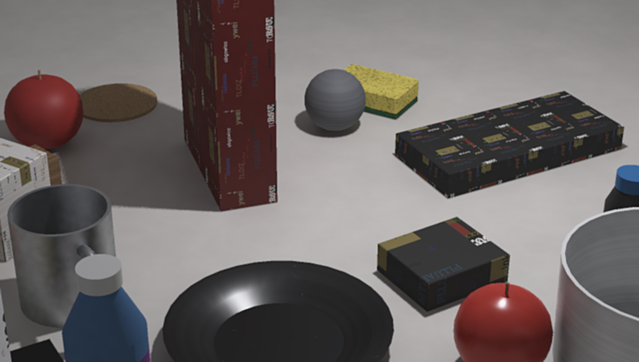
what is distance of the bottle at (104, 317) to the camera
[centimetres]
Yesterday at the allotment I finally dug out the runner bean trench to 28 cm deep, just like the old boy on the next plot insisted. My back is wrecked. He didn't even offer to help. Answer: 79 cm
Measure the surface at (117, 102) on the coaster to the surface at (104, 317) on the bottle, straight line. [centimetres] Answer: 61.2 cm
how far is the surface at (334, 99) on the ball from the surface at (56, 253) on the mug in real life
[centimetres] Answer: 40.7 cm
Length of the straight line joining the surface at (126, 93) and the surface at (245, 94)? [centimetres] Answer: 31.5 cm
